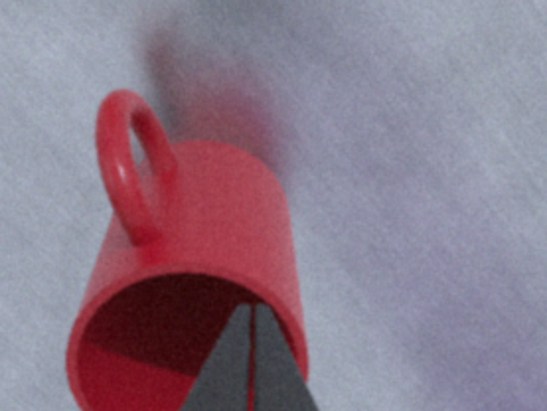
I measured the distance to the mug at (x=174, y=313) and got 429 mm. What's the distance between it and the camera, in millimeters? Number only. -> 429
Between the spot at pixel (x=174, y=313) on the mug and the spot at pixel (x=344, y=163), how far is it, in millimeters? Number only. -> 122
